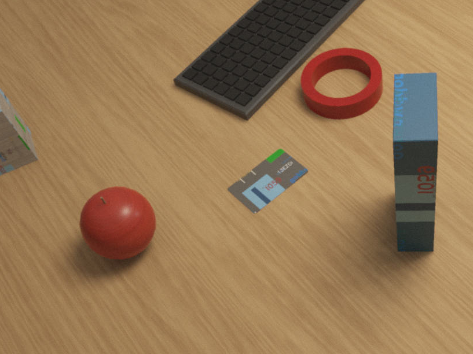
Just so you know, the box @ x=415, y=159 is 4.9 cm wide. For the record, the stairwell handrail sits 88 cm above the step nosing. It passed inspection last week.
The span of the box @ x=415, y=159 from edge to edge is 4.9 cm.
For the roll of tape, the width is 13.1 cm.
